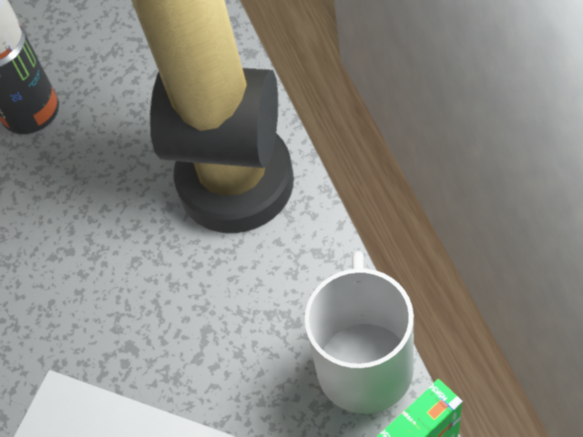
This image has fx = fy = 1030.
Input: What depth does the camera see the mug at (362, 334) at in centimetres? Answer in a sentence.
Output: Relative to the camera, the mug at (362, 334) sits at a depth of 95.2cm.
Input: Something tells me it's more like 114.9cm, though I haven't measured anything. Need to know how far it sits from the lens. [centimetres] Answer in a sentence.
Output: The distance between the lens and the mug at (362, 334) is 95.2cm.
